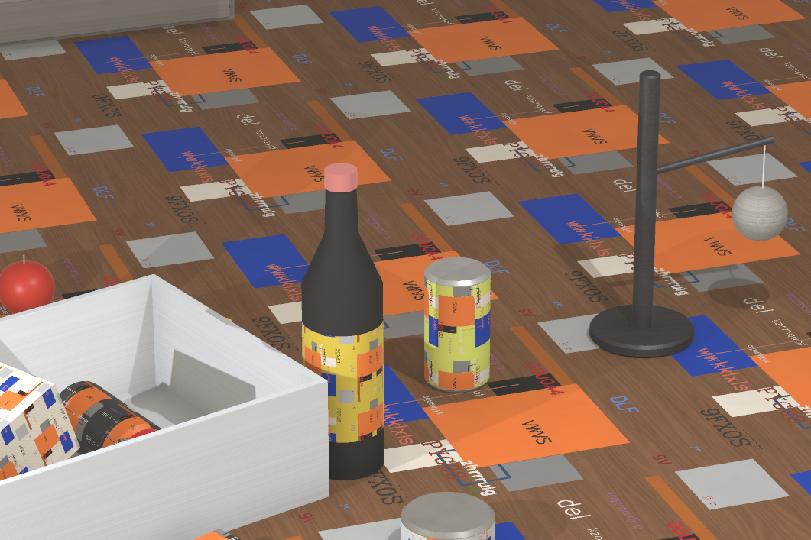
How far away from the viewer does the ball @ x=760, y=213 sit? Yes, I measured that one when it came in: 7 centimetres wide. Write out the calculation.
True span = 7.0 cm (your figure)
Endpoints: (732, 213), (787, 213)
Span in pixels = 787 - 732 = 55 px
Focal length ≈ 3000 px
Distance = focal length · true span / span in pixels = 3000 · 7.0 / 55 = 381.8 cm
